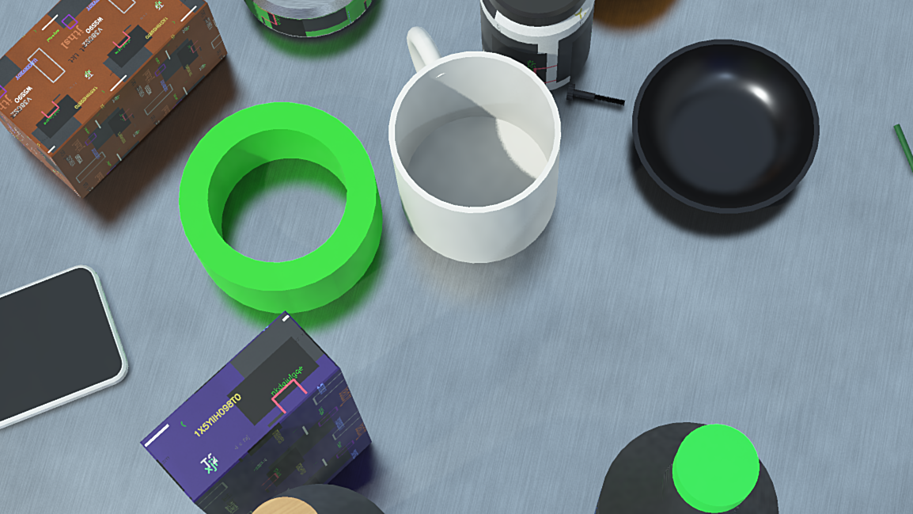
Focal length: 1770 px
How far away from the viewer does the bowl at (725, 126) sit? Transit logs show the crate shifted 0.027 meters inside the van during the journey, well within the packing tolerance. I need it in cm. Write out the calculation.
True span ≈ 10.2 cm
Endpoints: (632, 126), (819, 126)
Apparent span = 819 - 632 = 187 px
Distance from the camera = focal length × true span / apparent span = 1770 × 10.2 / 187 = 96.5 cm
